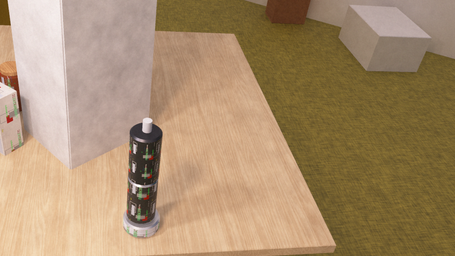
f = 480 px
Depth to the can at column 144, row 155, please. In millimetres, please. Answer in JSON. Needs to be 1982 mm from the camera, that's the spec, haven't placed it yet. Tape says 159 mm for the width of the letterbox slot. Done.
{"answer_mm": 961}
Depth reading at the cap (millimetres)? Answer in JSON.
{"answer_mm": 947}
